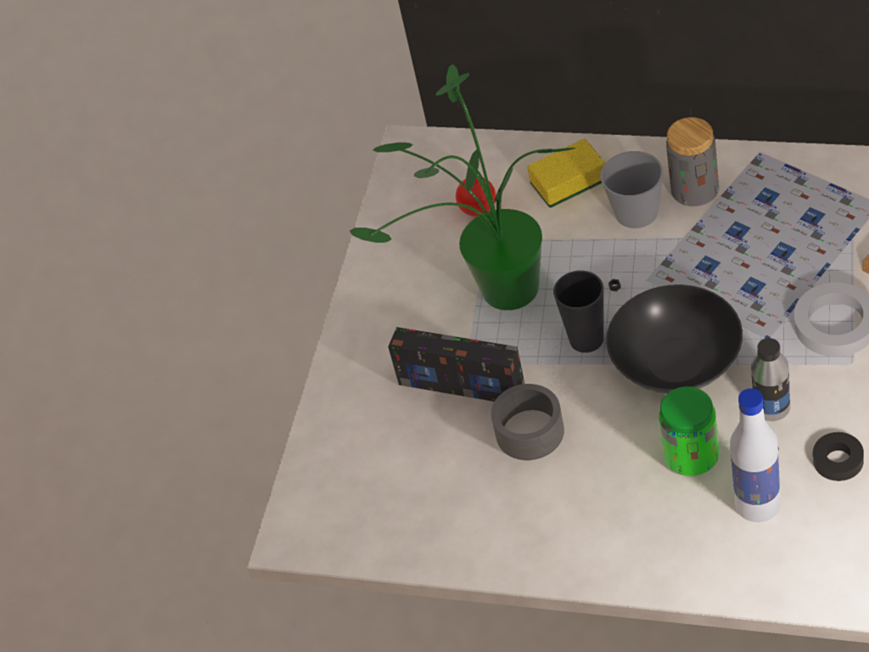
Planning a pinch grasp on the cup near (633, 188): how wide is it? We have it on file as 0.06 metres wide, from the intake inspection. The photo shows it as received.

0.06 metres

